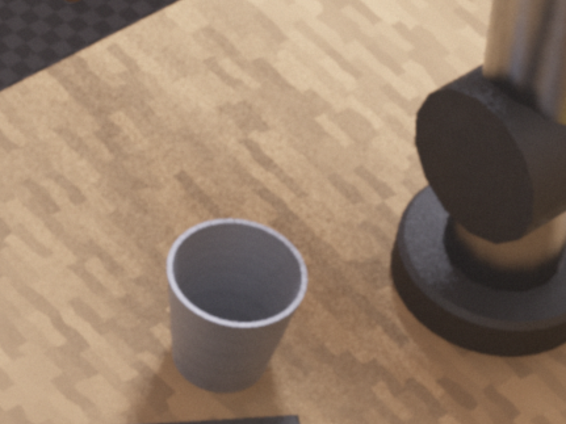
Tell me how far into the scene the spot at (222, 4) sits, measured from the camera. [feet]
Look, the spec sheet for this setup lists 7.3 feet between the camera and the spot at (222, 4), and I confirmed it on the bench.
No need to estimate: it's 7.3 feet.
